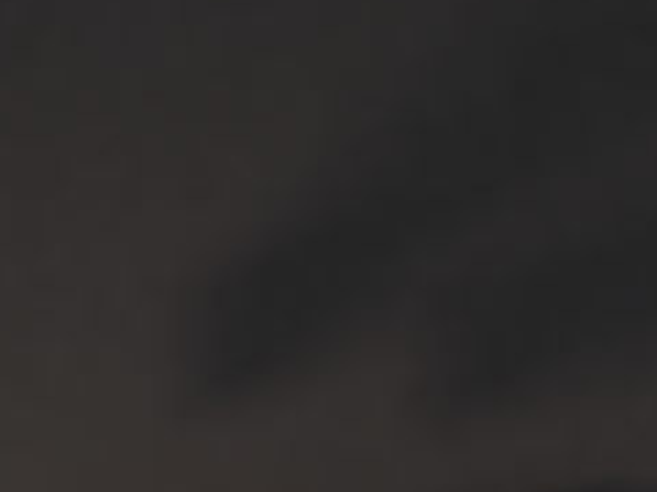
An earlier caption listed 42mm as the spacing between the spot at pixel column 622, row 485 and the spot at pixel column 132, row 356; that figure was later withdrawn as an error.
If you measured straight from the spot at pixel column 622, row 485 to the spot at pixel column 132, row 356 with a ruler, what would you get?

85mm or so.

